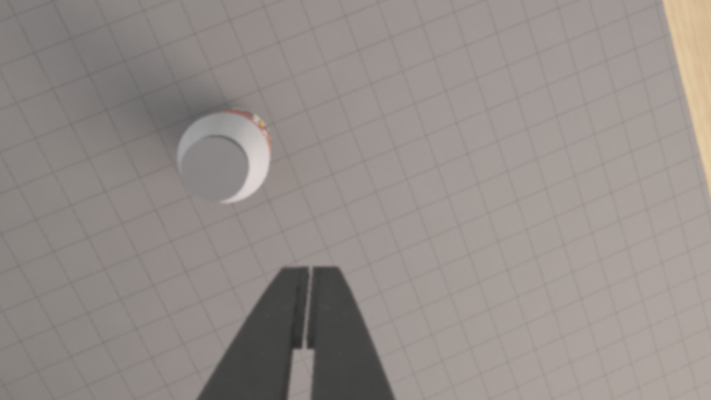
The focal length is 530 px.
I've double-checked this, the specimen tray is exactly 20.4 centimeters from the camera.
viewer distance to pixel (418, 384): 43.4 centimeters
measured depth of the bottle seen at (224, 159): 24 centimeters
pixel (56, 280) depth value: 37.6 centimeters
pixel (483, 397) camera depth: 44.5 centimeters
